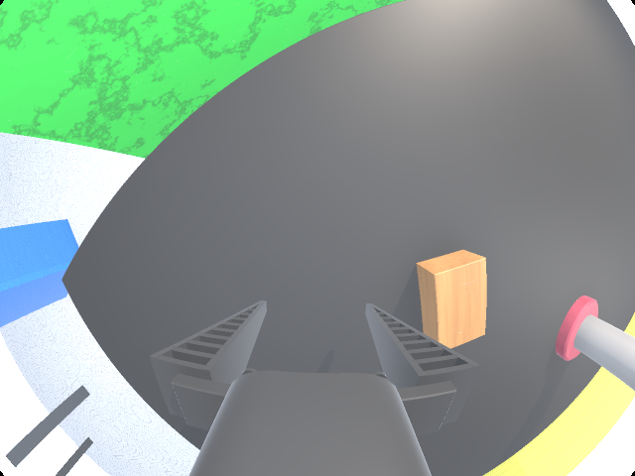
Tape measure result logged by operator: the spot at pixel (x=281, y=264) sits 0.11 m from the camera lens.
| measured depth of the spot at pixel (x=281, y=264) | 0.11 m |
